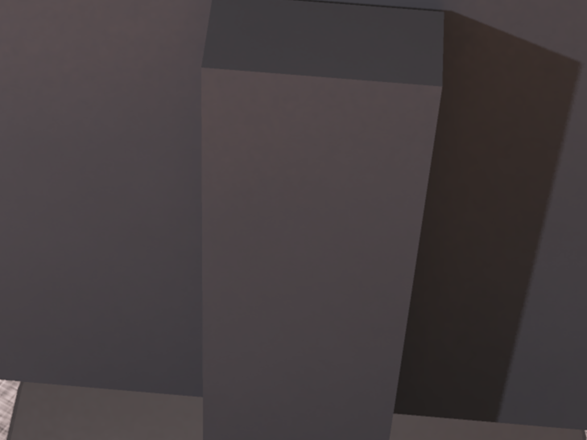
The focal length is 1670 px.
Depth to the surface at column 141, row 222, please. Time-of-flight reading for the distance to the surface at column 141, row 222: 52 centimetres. 52 centimetres.
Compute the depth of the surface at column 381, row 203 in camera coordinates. 46 centimetres.
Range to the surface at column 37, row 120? 48.8 centimetres.
